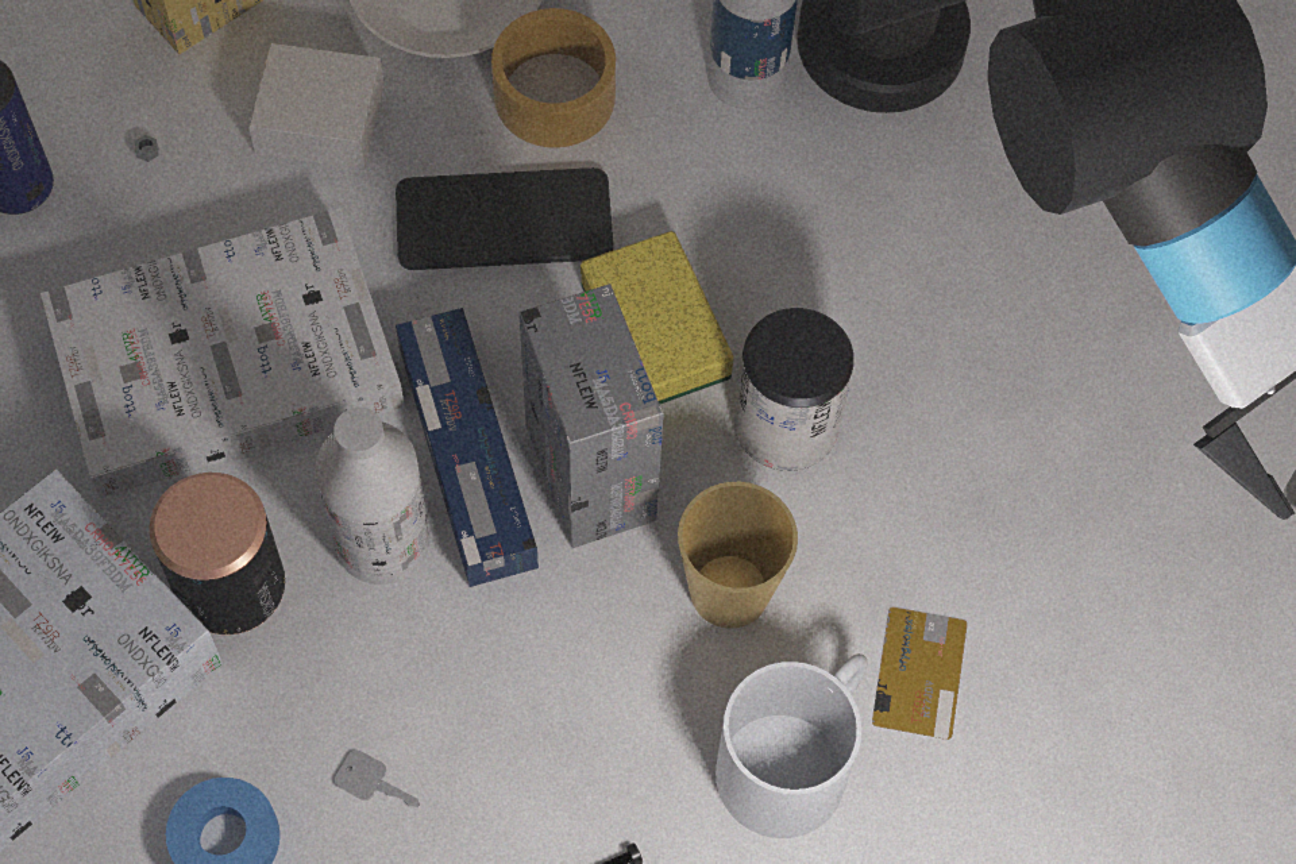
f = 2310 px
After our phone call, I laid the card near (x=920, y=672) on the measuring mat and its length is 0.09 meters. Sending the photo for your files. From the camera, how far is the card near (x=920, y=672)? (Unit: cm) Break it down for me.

Real span = 9.0 cm (as stated)
Edge pixels: (911, 732), (929, 614)
Span in the image = √((929 - 911)² + (732 - 614)²) = 119 px
Depth = focal length × real span / span in the image = 2310 × 9.0 / 119 = 174.7 cm
